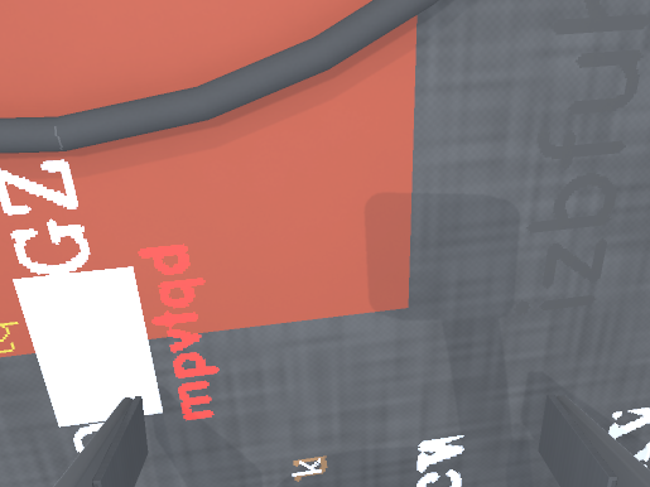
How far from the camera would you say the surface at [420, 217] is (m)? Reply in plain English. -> Roughly 0.126 metres from the viewpoint.
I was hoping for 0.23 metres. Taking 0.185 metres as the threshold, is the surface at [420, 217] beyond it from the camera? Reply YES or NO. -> NO
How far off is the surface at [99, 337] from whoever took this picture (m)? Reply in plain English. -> I'd estimate 0.125 metres.
